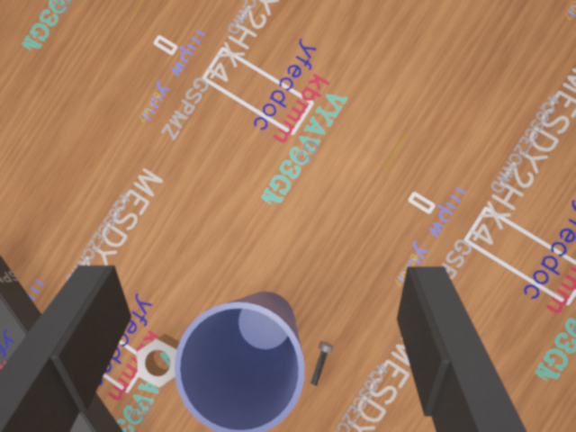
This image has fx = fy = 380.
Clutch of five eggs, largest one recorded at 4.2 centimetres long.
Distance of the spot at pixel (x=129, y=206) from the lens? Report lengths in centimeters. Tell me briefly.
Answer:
Roughly 32.2 cm from the viewpoint.
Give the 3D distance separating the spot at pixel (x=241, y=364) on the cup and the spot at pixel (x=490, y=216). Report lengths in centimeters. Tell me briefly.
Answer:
Approximately 22.2 cm.
